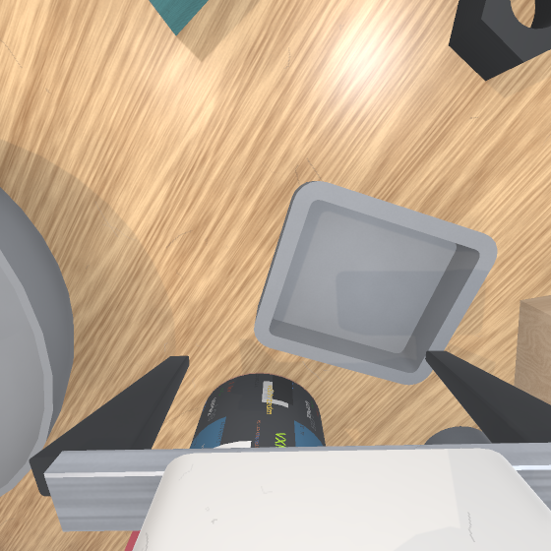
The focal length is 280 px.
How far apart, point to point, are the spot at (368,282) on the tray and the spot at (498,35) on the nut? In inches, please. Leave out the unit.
4.1
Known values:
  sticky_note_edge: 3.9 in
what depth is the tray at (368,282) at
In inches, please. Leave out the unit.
5.8
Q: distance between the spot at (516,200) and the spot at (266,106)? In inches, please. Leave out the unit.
5
